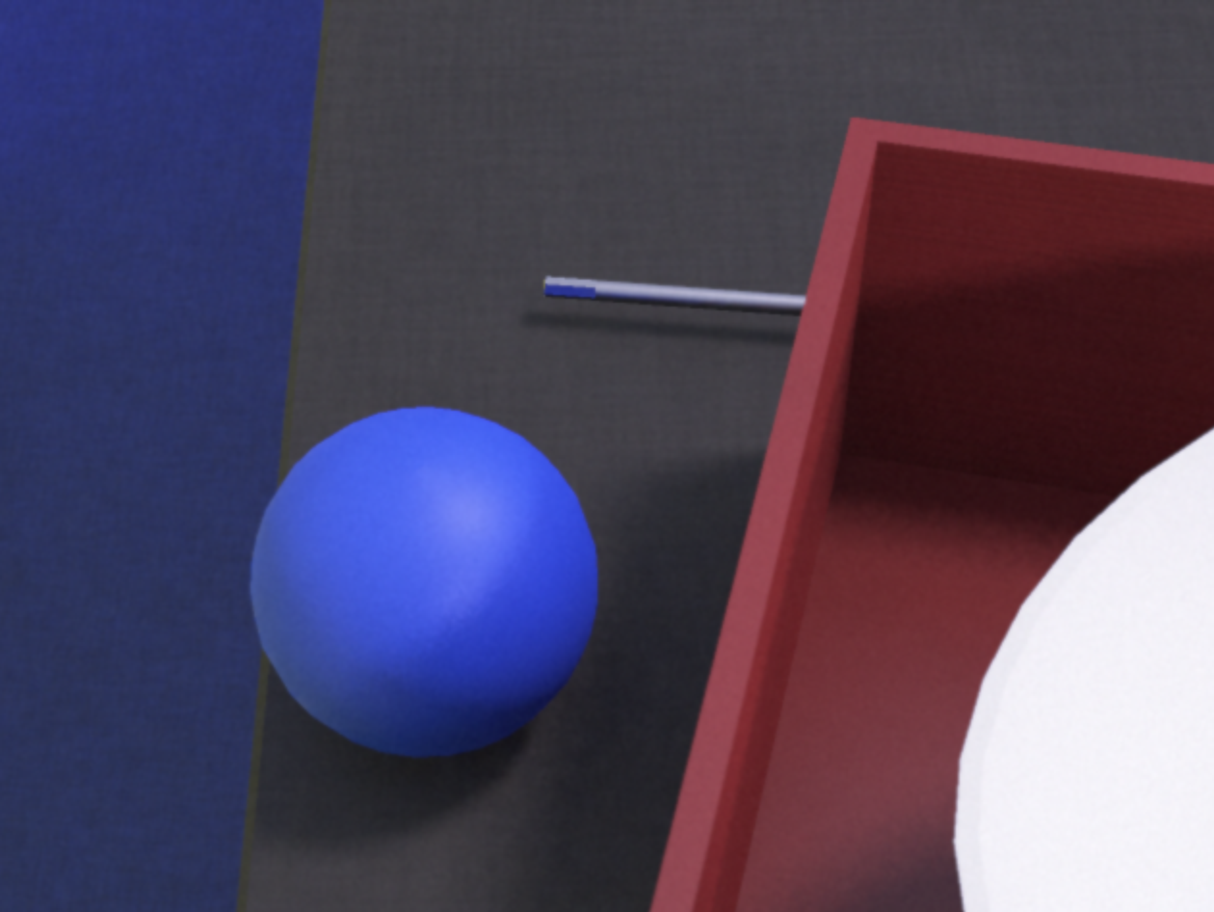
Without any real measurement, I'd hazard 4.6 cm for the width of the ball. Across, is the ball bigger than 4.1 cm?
yes
